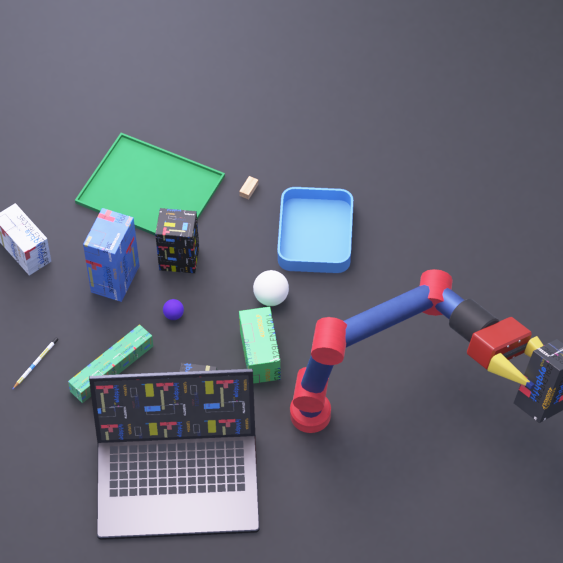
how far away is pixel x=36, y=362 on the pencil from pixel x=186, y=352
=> It's about 1 ft.
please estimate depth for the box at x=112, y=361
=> I'd say 12.5 ft.
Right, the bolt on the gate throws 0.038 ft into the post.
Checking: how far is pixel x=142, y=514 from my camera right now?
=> Looks like 11.9 ft.
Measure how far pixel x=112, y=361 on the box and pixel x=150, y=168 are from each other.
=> ~1.7 ft
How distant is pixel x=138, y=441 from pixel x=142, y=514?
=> I'd say 0.5 ft.
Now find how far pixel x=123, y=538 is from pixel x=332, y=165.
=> My estimate is 3.2 ft.
